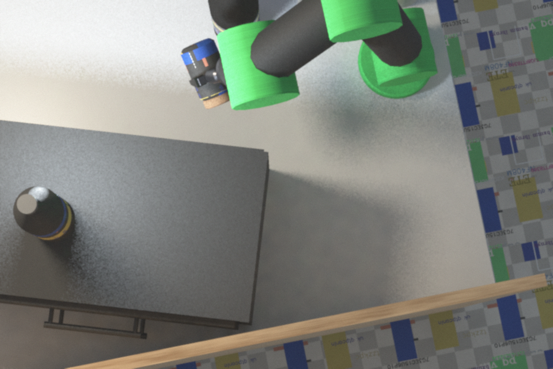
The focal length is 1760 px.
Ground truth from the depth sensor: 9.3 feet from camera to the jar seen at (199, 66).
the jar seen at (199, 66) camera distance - 9.3 feet
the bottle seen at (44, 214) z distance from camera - 8.6 feet
